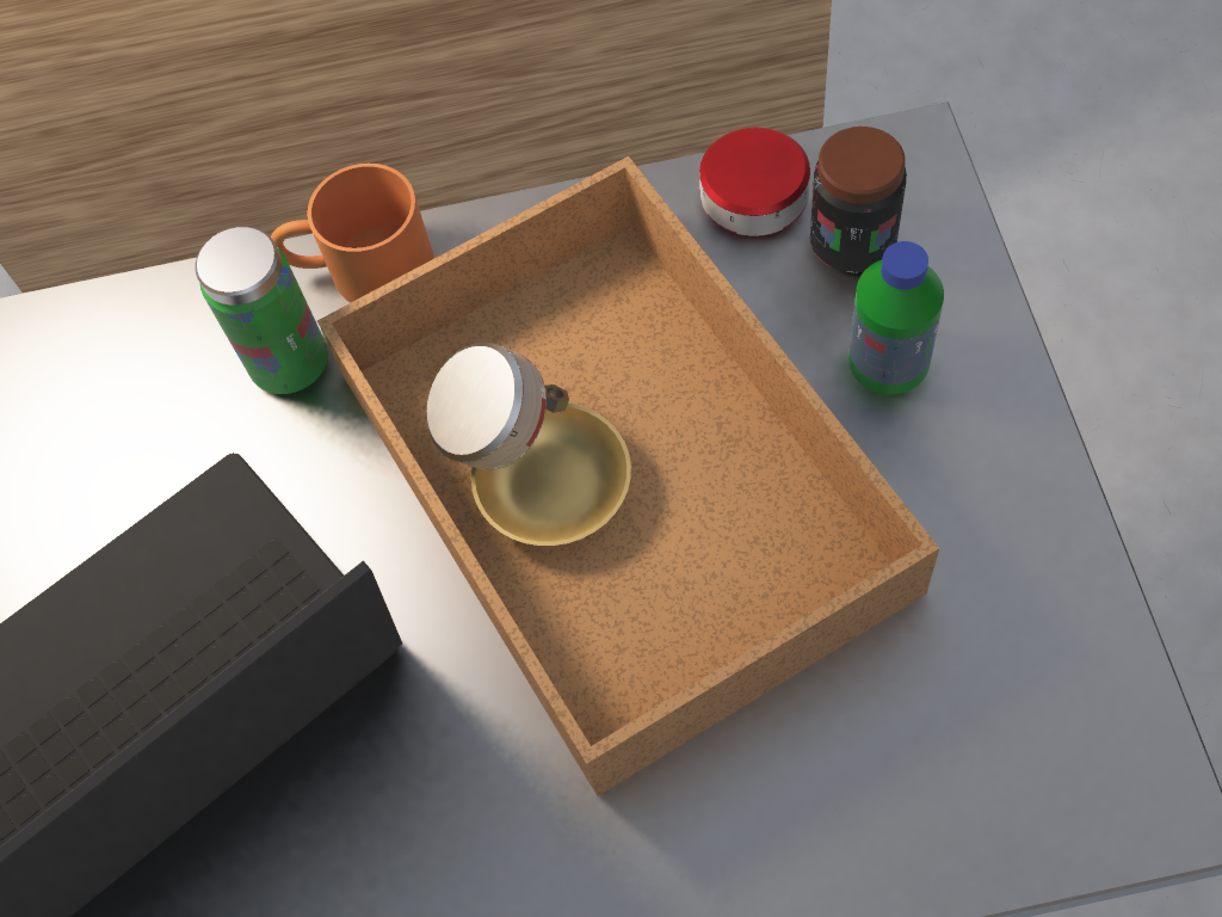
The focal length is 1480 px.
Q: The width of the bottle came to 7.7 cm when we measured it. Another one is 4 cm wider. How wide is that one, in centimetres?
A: That would be 11.7 cm.
